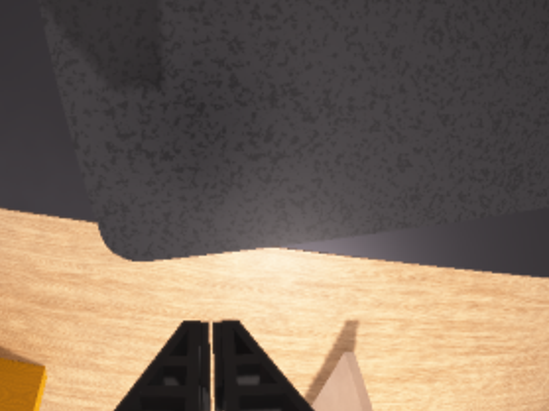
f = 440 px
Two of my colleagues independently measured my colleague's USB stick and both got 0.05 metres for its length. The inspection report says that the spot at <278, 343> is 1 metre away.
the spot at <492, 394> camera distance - 1.35 metres
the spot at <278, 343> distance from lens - 1 metre
